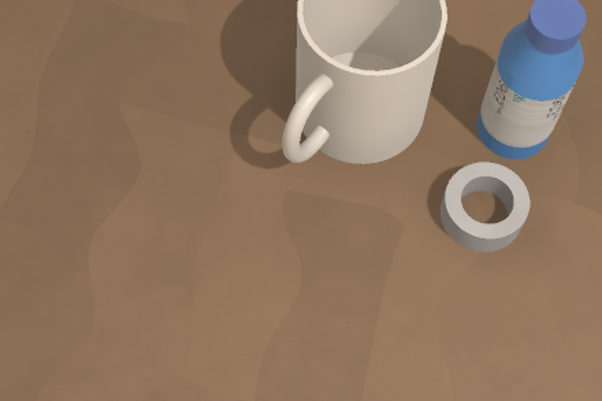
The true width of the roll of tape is 50 millimetres.
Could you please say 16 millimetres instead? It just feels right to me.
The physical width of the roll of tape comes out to 50 millimetres.
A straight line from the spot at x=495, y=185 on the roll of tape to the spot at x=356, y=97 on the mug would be 111 millimetres long.
